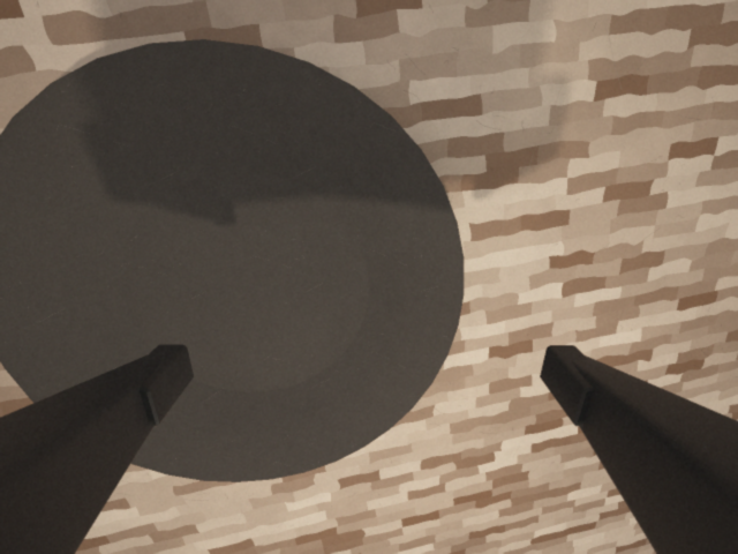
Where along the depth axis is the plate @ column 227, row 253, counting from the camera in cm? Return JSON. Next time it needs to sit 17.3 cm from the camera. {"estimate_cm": 15.3}
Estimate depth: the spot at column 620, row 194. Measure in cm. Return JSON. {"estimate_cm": 17.8}
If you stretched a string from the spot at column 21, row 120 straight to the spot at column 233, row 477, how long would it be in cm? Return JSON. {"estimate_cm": 17.1}
